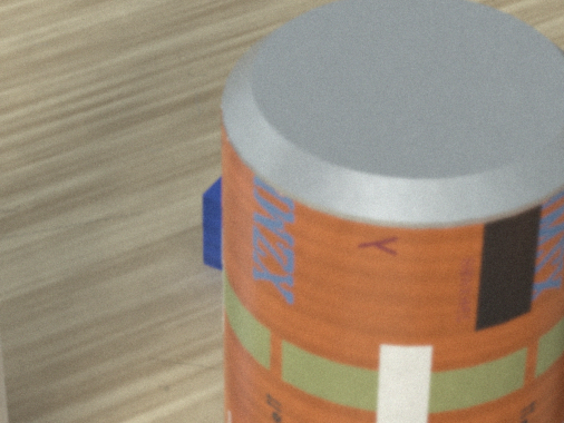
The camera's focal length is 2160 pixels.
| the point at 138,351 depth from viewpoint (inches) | 17.8 |
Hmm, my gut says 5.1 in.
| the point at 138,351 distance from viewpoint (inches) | 17.8 |
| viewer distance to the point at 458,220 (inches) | 11 |
